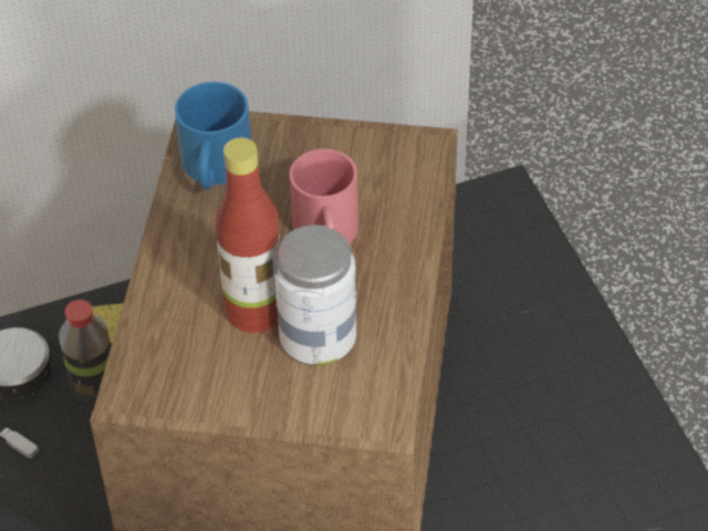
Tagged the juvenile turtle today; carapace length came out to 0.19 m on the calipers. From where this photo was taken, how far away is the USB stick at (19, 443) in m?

2.03 m

